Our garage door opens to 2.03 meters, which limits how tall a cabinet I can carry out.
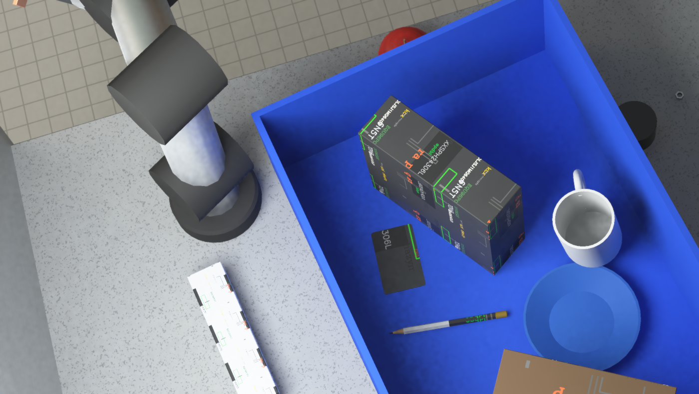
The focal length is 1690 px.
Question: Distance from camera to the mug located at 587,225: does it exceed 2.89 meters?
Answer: No.

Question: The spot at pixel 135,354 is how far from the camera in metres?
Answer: Around 2.15 meters.

